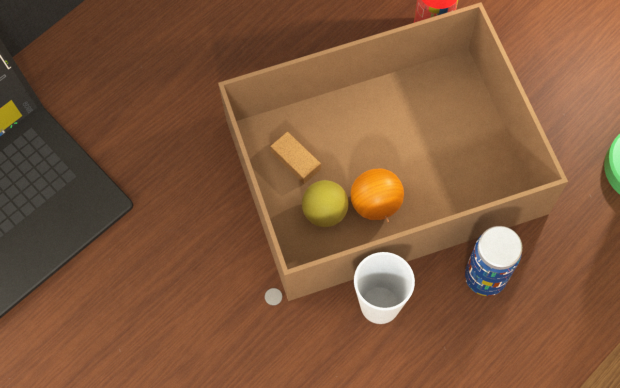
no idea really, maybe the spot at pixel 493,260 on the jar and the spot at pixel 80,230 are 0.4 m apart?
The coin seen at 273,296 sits 1.35 m from the camera.
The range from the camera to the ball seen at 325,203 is 1.33 m.
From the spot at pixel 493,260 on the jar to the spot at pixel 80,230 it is 0.59 m.
